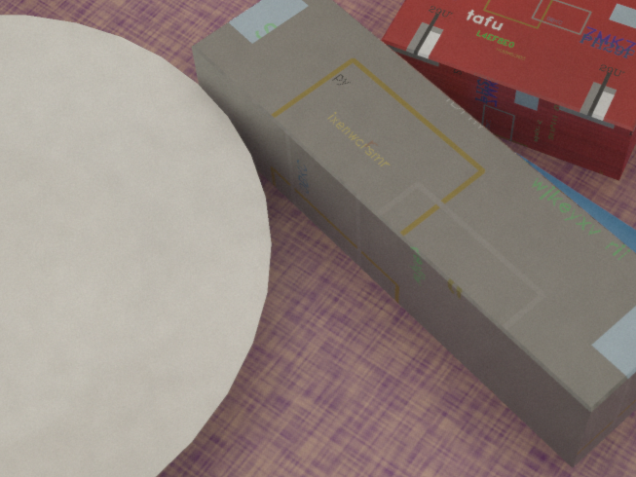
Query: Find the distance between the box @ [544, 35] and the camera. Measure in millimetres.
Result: ~419 millimetres
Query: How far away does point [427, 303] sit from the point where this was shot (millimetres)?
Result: ~381 millimetres
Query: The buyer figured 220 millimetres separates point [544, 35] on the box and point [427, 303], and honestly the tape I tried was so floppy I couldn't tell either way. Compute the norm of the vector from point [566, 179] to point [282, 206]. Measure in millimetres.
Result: ~95 millimetres
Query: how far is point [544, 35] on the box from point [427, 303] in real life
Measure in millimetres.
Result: ~103 millimetres
